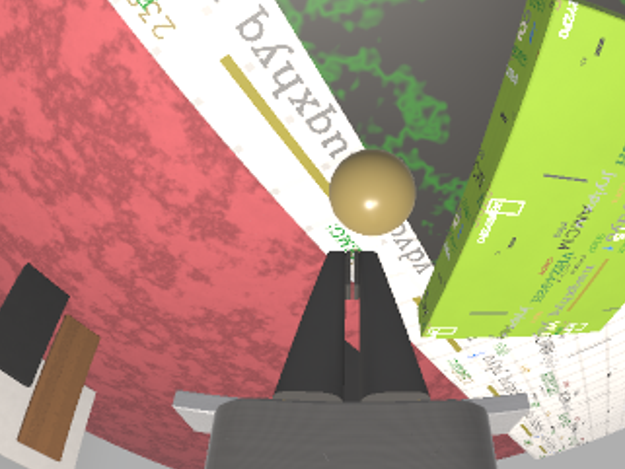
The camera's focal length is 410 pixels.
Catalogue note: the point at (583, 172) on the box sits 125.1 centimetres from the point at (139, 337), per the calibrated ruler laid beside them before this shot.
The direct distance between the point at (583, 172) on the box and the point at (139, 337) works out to 125.1 centimetres.
